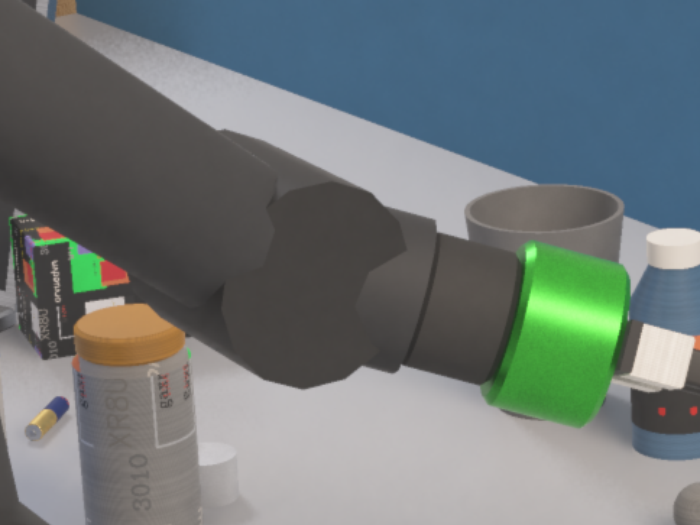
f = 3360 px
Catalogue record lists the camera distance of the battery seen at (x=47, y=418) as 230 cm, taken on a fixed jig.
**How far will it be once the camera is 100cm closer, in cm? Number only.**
130

